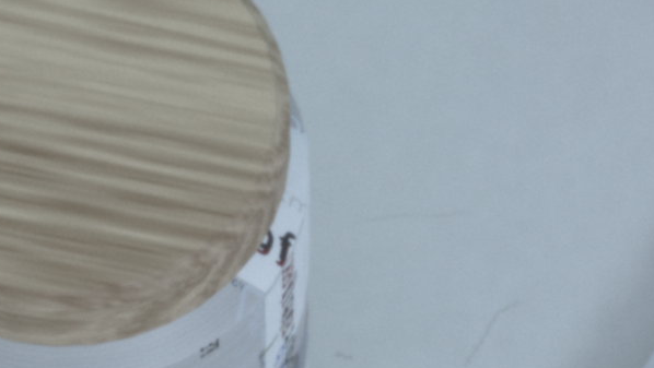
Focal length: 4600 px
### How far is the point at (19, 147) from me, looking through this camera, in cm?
About 62.5 cm.

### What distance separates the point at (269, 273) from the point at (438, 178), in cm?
About 12.6 cm.

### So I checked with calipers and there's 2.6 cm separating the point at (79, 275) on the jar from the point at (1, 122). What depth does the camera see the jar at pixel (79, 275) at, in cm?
About 62.3 cm.

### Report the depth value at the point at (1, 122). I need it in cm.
About 63.4 cm.

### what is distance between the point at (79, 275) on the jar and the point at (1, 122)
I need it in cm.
2.6 cm.

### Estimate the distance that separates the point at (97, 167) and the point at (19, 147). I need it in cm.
About 1.1 cm.

